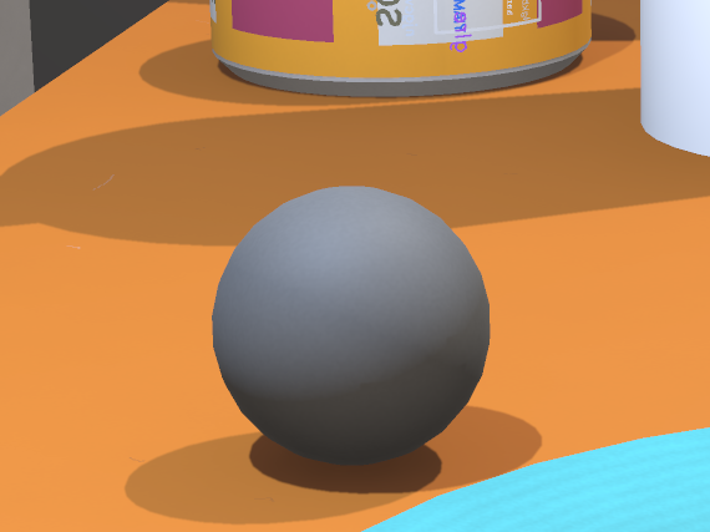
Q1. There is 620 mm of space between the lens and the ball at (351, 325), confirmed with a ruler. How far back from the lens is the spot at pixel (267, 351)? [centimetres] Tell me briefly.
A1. 62.5 centimeters from the camera.

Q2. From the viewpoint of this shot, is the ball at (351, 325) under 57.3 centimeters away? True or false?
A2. False.

